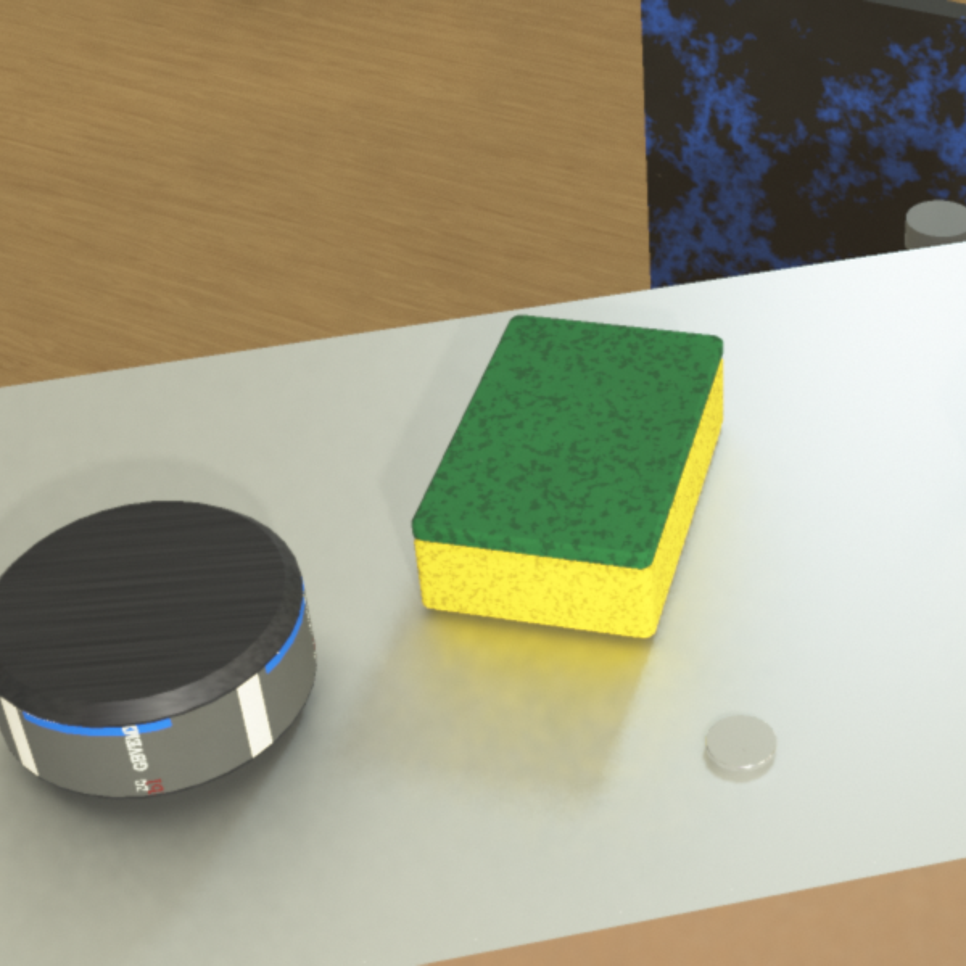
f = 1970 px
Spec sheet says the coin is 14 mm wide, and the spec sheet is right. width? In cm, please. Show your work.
Actual span = 1.4 cm (given)
Answer: 1.4 cm
